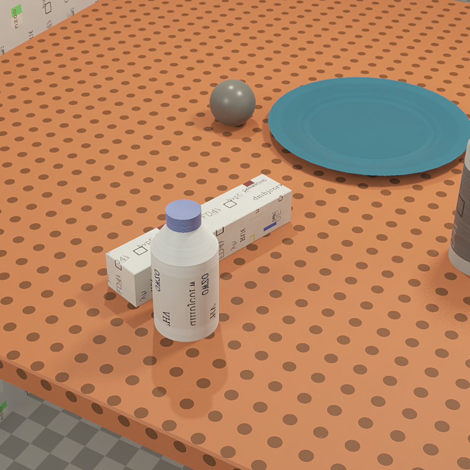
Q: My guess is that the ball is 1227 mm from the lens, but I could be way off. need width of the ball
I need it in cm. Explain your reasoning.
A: Depth ≈ 109.2 cm
Edge pixels: (209, 102), (255, 102)
Span in the image = 255 - 209 = 46 px
Focal length ≈ 910 px
Real span = depth × span in the image / focal length = 109.2 × 46 / 910 = 5.5 cm
